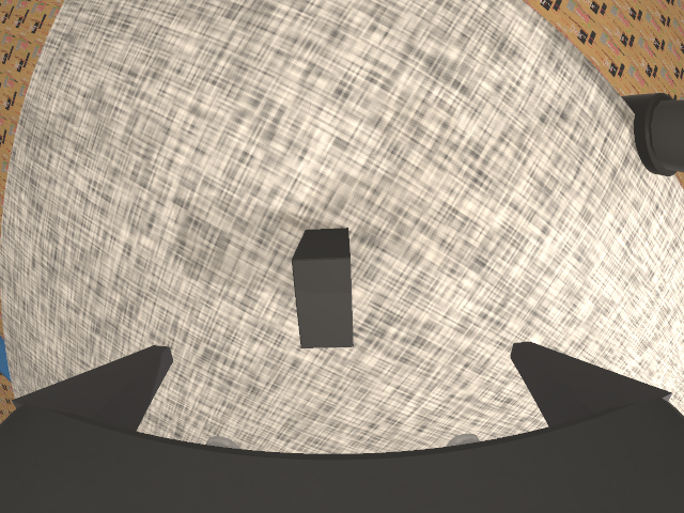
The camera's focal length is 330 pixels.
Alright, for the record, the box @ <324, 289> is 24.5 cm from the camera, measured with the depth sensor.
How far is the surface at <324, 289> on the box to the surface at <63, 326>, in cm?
Around 44.8 cm.

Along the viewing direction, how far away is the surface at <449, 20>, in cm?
Around 26.1 cm.

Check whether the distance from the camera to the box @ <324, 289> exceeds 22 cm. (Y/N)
Y.

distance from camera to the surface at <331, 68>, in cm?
Around 28 cm.

